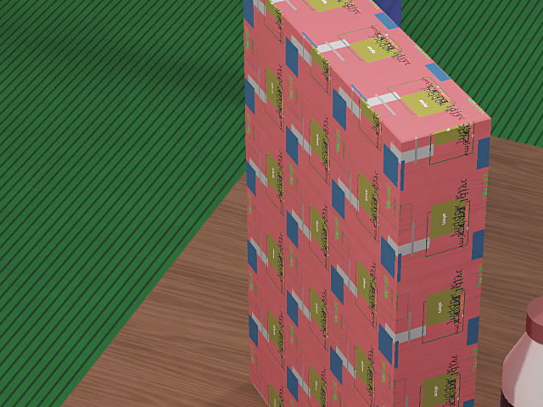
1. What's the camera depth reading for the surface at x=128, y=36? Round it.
approx. 3.4 m
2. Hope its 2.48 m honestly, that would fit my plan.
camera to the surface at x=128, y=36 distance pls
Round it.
approx. 3.4 m
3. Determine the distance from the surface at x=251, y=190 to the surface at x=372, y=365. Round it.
approx. 0.16 m
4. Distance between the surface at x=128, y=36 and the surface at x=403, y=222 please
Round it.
approx. 2.31 m
